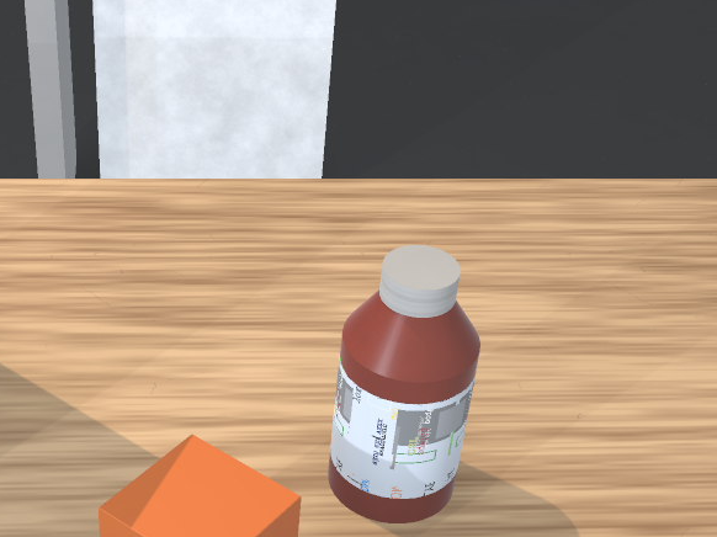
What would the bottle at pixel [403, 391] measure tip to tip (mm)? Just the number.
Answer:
120
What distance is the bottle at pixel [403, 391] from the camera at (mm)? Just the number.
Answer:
536
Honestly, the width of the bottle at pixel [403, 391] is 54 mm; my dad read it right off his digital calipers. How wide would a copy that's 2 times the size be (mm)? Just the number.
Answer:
108
